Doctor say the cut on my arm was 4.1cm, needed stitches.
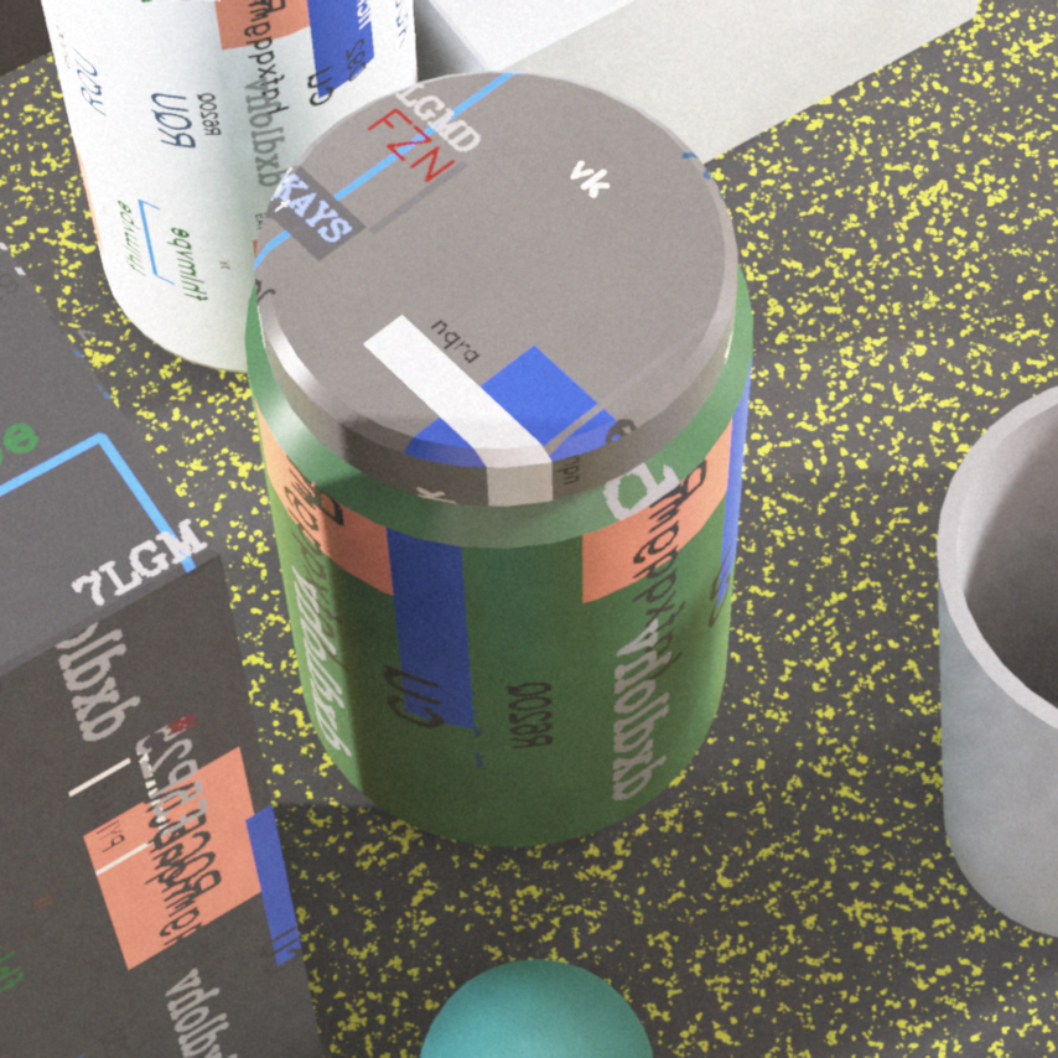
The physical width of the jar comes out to 7.8cm.
